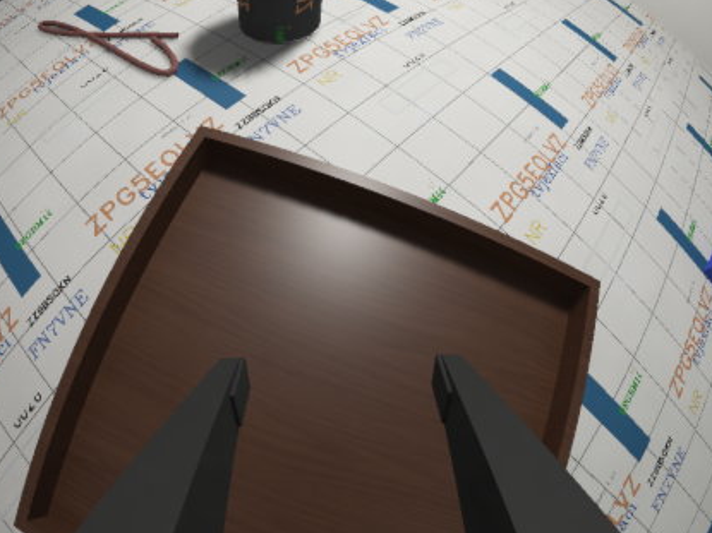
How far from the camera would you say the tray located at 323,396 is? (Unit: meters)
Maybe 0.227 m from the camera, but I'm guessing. 0.201 m
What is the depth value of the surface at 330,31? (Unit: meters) 0.315 m
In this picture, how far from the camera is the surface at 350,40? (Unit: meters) 0.313 m
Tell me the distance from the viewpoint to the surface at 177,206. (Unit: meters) 0.229 m
